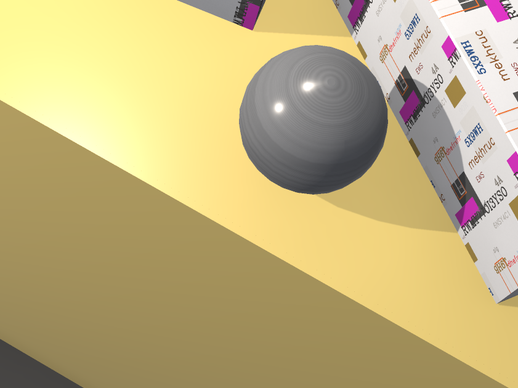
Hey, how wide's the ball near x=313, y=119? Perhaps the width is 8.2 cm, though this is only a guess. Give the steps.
Depth ≈ 40.8 cm
Edges: (244, 96), (383, 142)
Apparent size = √((383 − 244)² + (142 − 96)²) = 146 px
Focal length ≈ 940 px
True size = depth × apparent size ÷ focal length = 40.8 × 146 ÷ 940 = 6.3 cm
